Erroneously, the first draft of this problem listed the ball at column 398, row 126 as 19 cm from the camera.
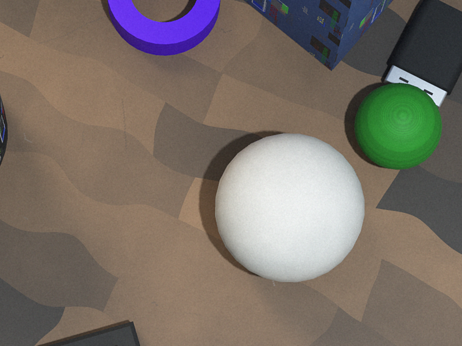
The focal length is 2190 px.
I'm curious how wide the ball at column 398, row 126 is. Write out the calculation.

Depth ~ 99.1 cm
Edges: (367, 95), (429, 156)
Apparent size = sqrt((429 - 367)**2 + (156 - 95)**2) = 87 px
True size = depth * apparent size / focal length = 99.1 * 87 / 2190 = 3.9 cm
